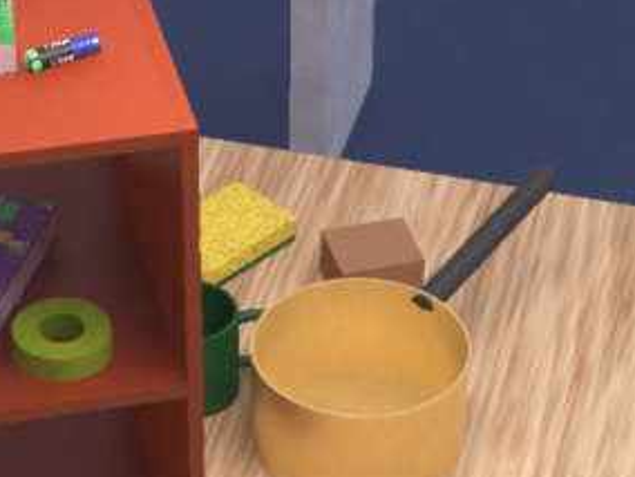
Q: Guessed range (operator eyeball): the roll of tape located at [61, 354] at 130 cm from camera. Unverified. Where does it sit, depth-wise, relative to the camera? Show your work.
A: Physical size ≈ 6.5 cm
Endpoints: (14, 339), (110, 339)
Apparent size = 110 − 14 = 96 px
Focal length ≈ 2700 px
Depth = focal length × physical size ÷ apparent size = 2700 × 6.5 ÷ 96 = 182.8 cm
